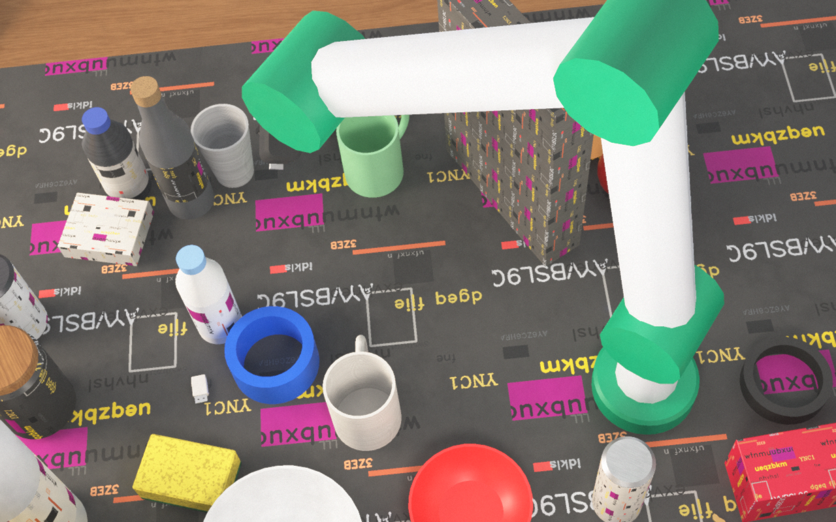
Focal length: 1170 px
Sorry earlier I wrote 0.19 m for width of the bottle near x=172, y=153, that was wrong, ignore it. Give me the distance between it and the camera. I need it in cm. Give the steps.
Physical size ~ 5.9 cm
Opposite edges: (145, 157), (192, 137)
Size in the image = sqrt((192 - 145)**2 + (157 - 137)**2) = 51 px
Distance from the camera = focal length * physical size / size in the image = 1170 * 5.9 / 51 = 135.4 cm
